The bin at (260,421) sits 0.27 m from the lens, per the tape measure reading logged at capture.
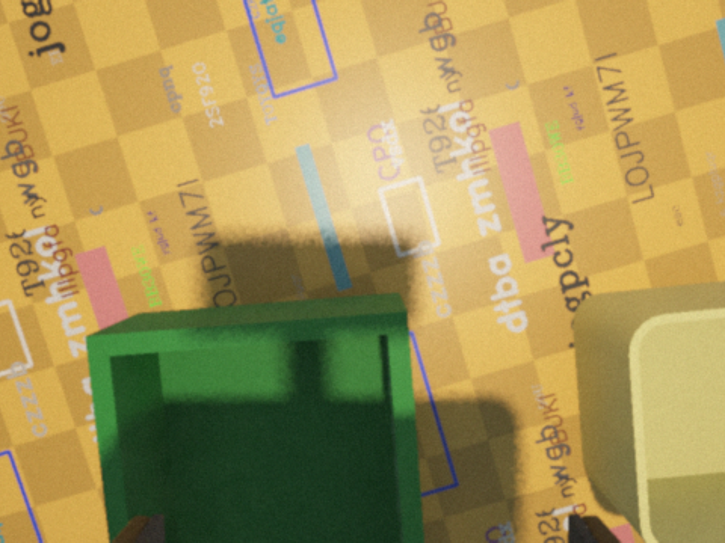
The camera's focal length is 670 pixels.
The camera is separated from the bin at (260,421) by 0.27 m.
